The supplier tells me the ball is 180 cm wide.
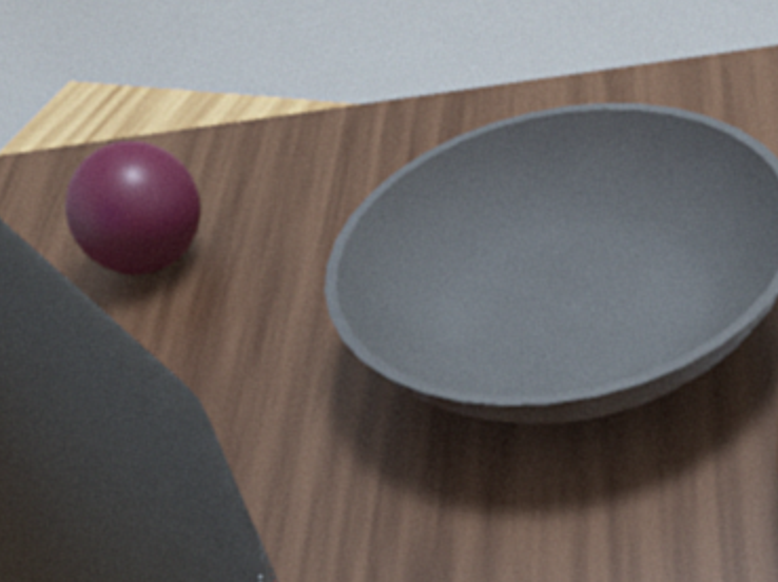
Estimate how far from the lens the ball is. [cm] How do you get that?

180 cm can't be right, so I'll go by the picture.
Real size ≈ 3.8 cm
Opposite edges: (66, 208), (199, 208)
Size in pixels = 199 − 66 = 133 px
Focal length ≈ 1670 px
Depth = focal length × real size ÷ size in pixels = 1670 × 3.8 ÷ 133 = 47.7 cm
